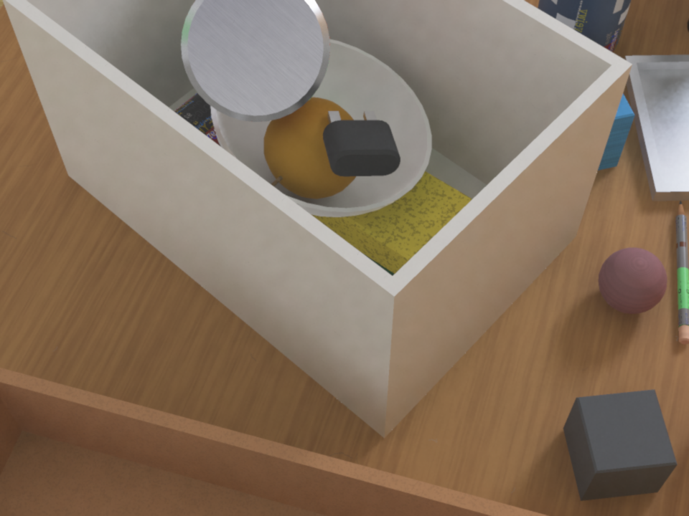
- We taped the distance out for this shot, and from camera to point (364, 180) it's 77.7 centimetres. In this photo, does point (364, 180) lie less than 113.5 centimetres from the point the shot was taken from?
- Yes
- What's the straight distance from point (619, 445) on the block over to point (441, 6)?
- About 32.1 centimetres
